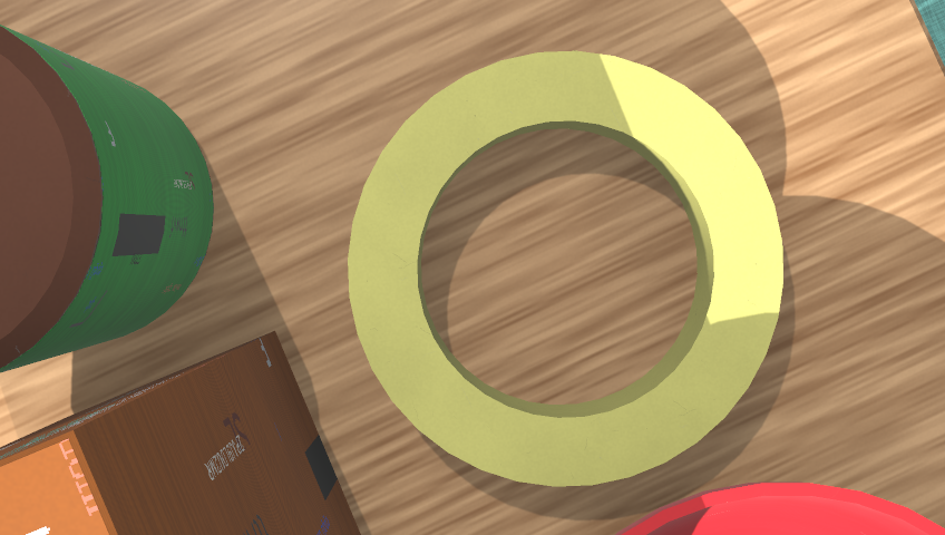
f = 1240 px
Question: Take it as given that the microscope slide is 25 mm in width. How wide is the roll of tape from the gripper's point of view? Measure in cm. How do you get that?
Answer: Depth ≈ 31.8 cm
Endpoints: (348, 269), (782, 269)
Apparent span = 782 - 348 = 434 px
Real span = depth × apparent span / focal length = 31.8 × 434 / 1240 = 11.1 cm
